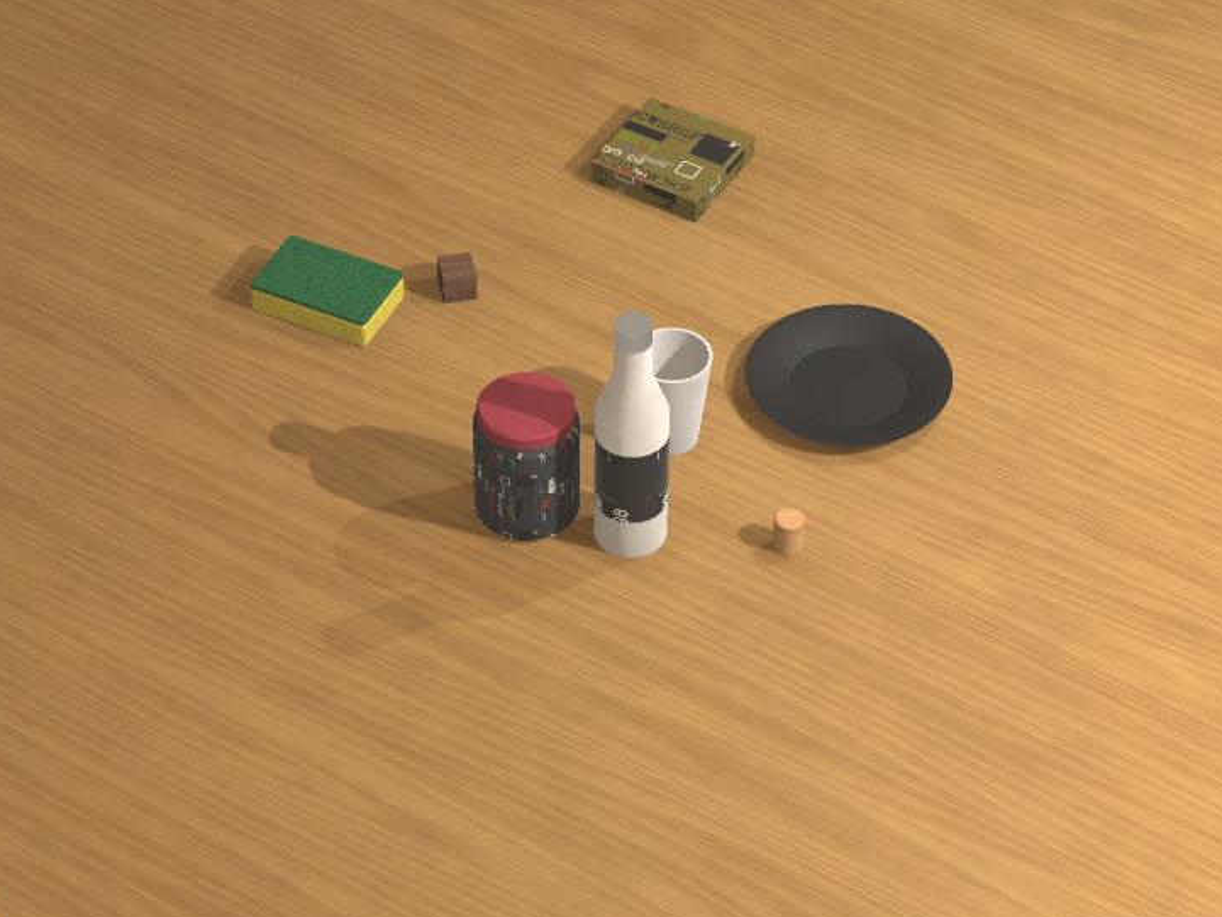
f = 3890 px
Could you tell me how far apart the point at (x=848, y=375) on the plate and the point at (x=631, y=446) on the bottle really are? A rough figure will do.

0.3 meters

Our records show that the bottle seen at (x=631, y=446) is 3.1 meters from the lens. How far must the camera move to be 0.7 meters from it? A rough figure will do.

2.4 meters

